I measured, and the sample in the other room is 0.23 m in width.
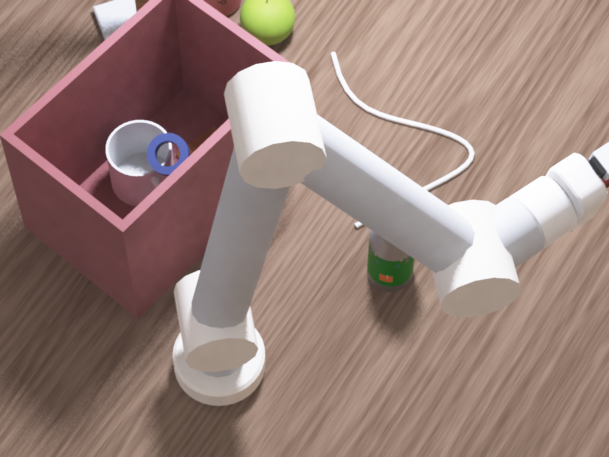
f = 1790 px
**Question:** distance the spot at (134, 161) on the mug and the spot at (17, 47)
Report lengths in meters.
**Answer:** Around 0.25 m.

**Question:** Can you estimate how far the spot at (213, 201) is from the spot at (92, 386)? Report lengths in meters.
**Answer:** Around 0.27 m.

